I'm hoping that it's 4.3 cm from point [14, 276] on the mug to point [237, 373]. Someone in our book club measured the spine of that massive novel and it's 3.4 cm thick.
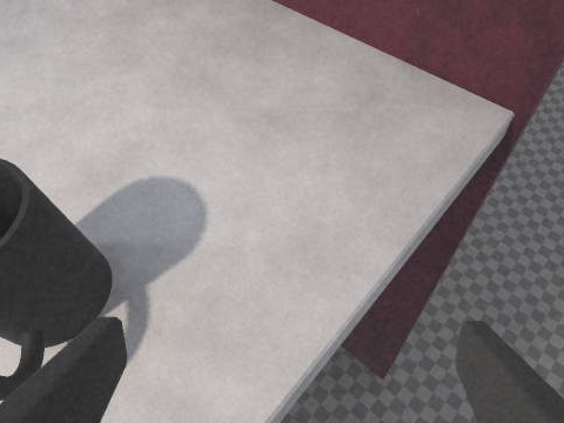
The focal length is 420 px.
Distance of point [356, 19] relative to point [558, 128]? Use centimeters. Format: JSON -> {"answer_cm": 150.1}
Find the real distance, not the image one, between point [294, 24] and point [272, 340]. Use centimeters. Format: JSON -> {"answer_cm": 29.2}
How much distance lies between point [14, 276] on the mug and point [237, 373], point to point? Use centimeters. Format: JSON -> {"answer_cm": 11.5}
